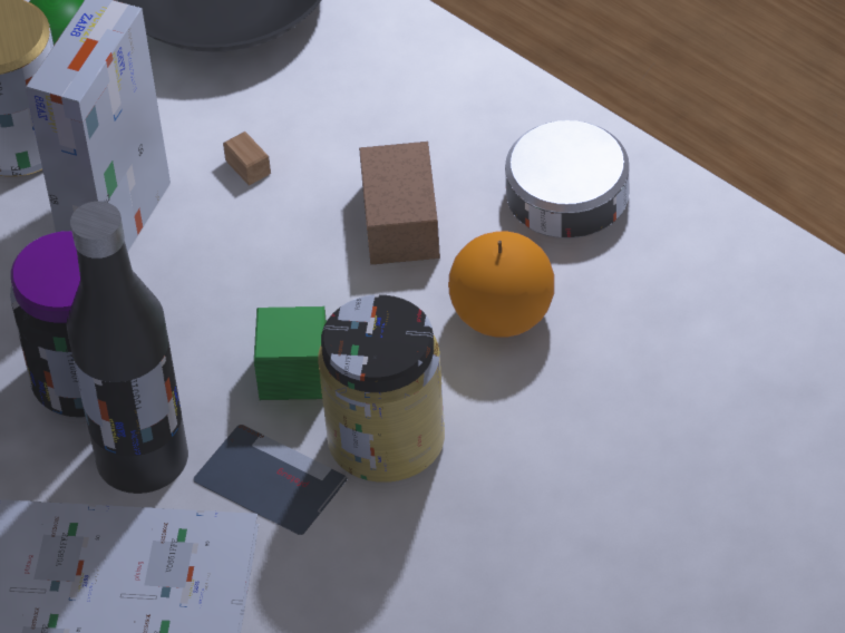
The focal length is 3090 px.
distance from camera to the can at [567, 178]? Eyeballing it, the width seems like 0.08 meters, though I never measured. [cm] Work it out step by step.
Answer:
True span ≈ 8.4 cm
Opposite edges: (505, 179), (629, 179)
Span in the image = 629 − 505 = 124 px
Depth = focal length × true span ÷ span in the image = 3090 × 8.4 ÷ 124 = 209.3 cm
